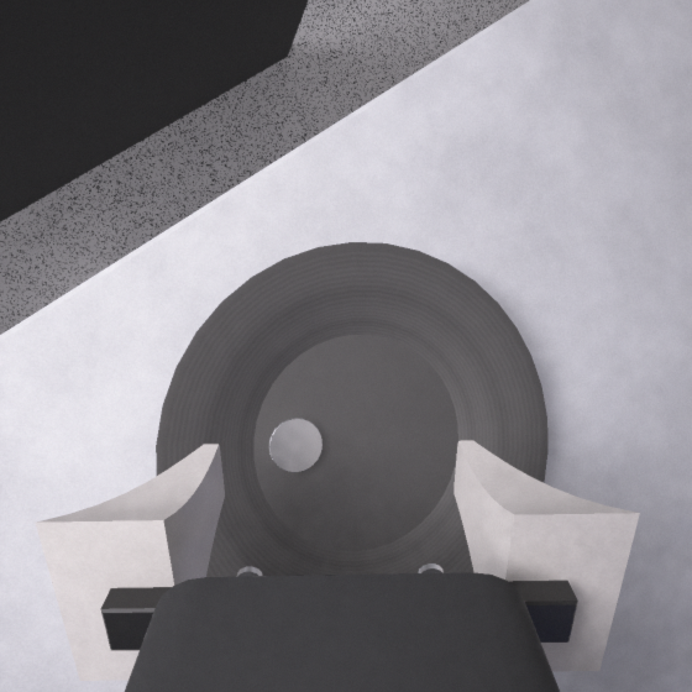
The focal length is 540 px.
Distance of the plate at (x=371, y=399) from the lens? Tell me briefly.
Relative to the camera, the plate at (x=371, y=399) sits at a depth of 7.8 in.
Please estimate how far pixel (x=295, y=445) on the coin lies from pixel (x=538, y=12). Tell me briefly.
Going straight from pixel (x=295, y=445) on the coin to pixel (x=538, y=12) covers 8 in.
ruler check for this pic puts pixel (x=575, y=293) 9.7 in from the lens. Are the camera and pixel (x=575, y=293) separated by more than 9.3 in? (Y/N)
Y.
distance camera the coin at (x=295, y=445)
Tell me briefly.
Relative to the camera, the coin at (x=295, y=445) sits at a depth of 7.9 in.
